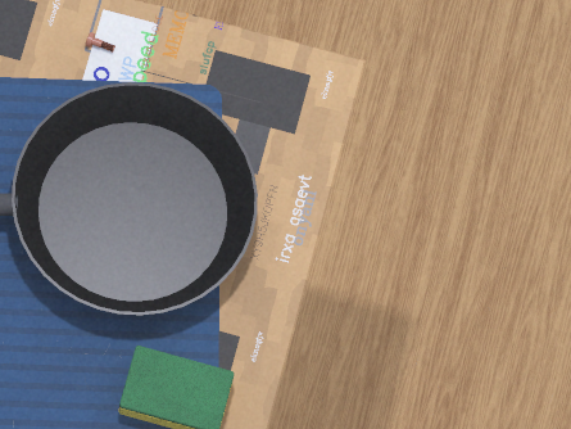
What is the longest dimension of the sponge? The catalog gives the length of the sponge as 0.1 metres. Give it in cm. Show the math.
True size ≈ 10.0 cm (your figure)
So the length is 10.0 cm.
